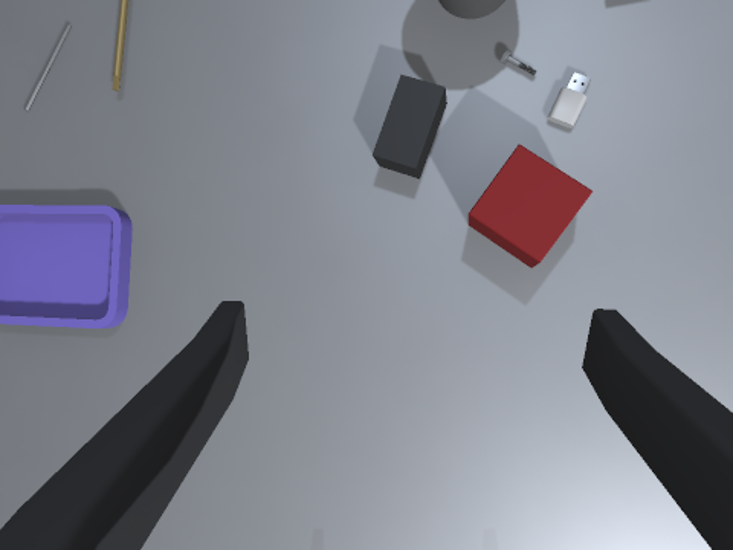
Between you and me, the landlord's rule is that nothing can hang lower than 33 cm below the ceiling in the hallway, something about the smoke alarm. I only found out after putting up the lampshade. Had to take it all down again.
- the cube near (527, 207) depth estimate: 34.4 cm
